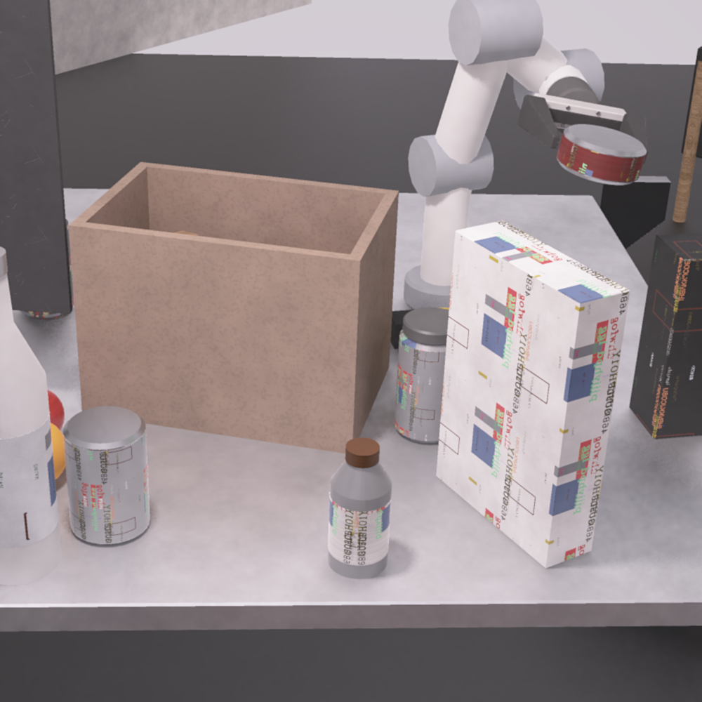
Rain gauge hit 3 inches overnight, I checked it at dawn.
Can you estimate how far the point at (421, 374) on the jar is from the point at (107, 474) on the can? 14 inches
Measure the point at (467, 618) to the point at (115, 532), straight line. 13 inches
